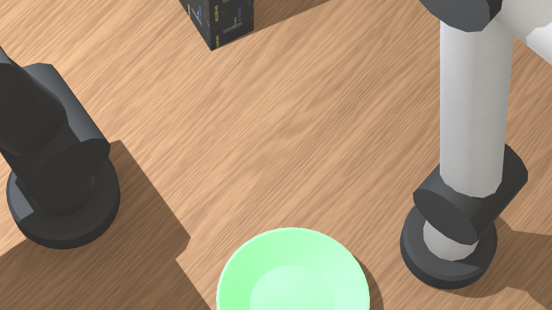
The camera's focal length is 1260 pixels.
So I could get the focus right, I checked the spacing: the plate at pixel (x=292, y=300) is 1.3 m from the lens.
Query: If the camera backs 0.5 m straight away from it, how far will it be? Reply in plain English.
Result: That would be 1.8 m.
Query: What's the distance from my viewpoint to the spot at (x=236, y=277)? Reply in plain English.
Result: The depth is 1.3 m.
